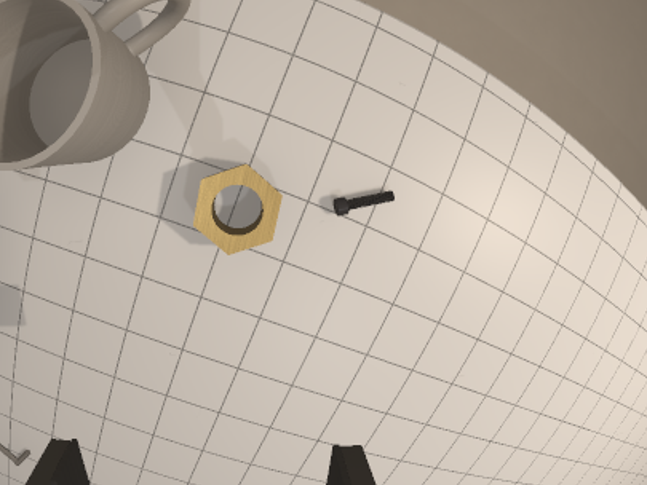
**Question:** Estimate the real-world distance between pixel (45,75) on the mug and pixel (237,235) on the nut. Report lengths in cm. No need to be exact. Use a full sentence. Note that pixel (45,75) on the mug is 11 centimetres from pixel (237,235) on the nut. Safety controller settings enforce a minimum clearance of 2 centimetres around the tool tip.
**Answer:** The distance from pixel (45,75) on the mug to pixel (237,235) on the nut is 11 centimetres.

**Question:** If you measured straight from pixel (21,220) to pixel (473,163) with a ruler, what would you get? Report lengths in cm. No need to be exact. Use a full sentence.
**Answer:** The straight-line distance between pixel (21,220) and pixel (473,163) is 21 centimetres.

